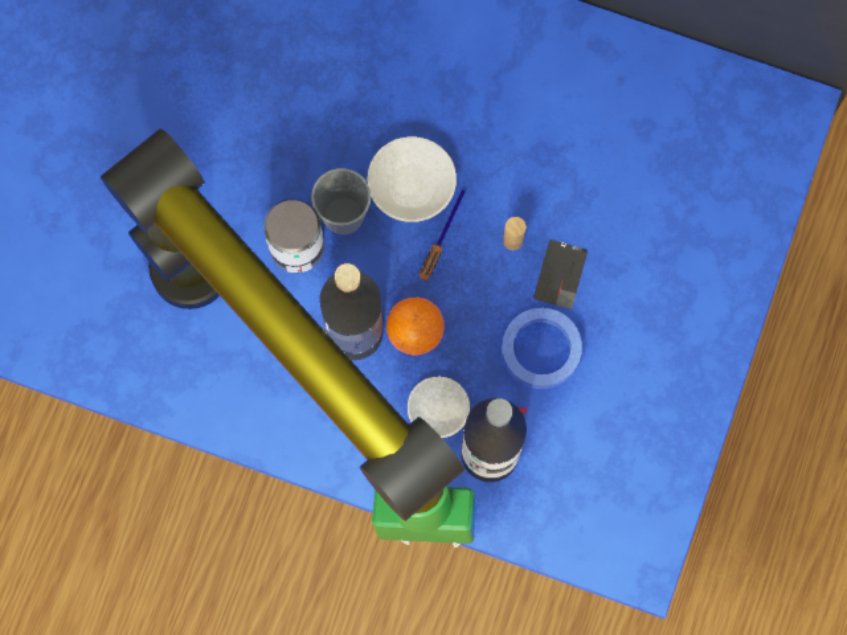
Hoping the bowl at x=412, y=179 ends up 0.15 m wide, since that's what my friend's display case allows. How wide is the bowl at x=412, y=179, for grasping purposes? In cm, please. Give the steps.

Distance from the camera ≈ 272.0 cm
Endpoints: (381, 149), (441, 209)
Apparent span = √((441 - 381)² + (209 - 149)²) = 85 px
Focal length ≈ 2020 px
Actual span = distance from the camera · apparent span / focal length = 272.0 · 85 / 2020 = 11.4 cm
